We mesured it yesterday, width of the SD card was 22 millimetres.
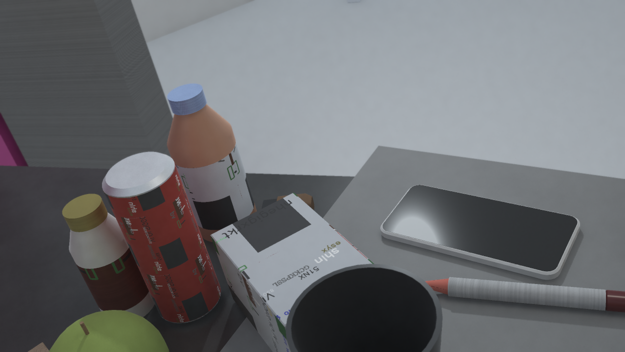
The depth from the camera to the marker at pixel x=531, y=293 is 464 millimetres.
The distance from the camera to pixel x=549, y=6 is 2944 millimetres.
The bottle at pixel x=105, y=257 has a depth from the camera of 498 millimetres.
